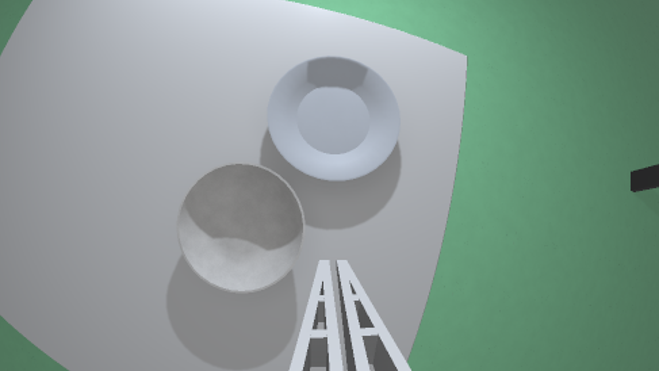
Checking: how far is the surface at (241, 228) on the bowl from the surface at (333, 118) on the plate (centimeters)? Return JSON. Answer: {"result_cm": 20}
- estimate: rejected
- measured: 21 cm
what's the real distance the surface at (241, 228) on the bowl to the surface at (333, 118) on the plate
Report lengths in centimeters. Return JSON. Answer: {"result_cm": 21}
